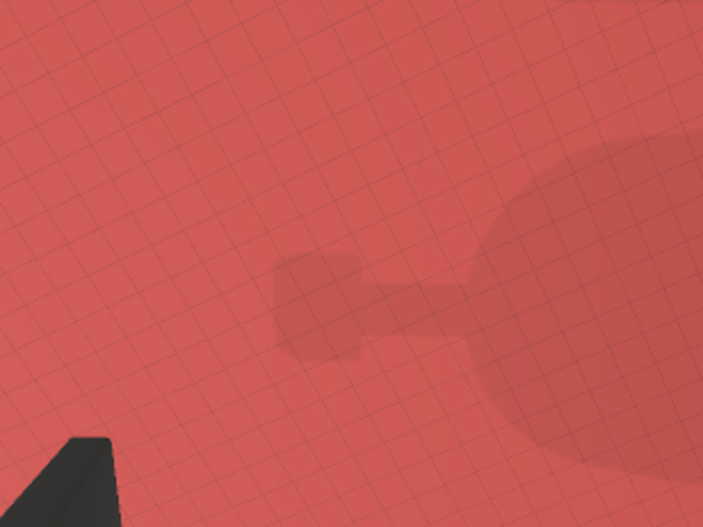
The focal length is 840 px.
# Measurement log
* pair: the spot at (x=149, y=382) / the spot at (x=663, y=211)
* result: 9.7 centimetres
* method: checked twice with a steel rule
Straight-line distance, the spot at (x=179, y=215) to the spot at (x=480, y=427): 6.6 centimetres.
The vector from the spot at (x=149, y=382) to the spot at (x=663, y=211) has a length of 9.7 centimetres.
